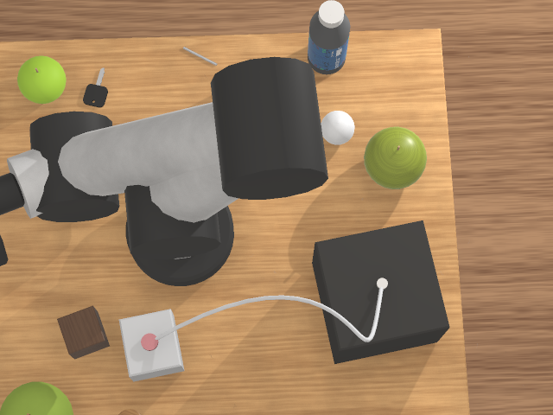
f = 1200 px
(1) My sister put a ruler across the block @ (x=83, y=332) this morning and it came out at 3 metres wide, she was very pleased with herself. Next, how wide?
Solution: About 0.05 metres, going by the photo. Is 3 metres a typo?
